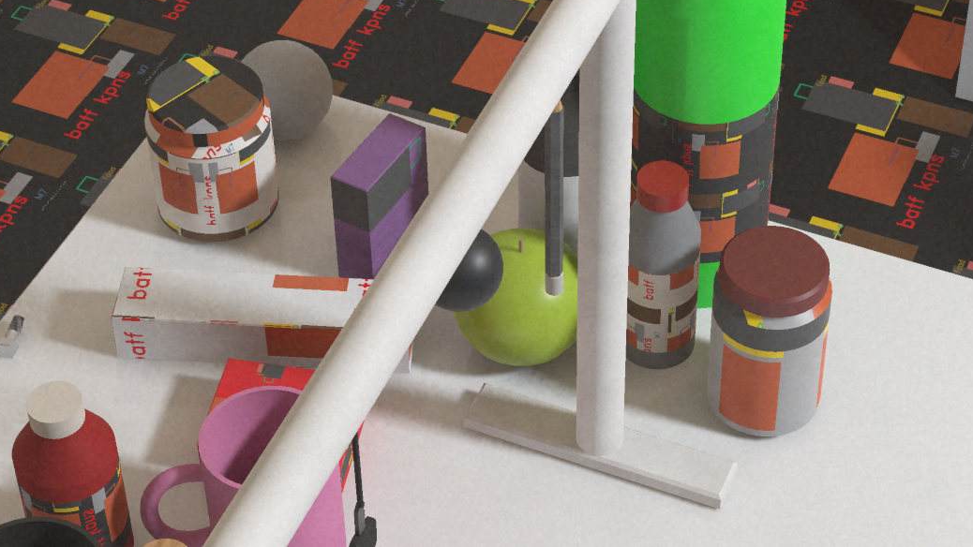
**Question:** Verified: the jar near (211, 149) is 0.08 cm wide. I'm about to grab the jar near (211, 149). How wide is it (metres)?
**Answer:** That 0.08 cm doesn't fit this picture. I'd estimate 0.08 m.

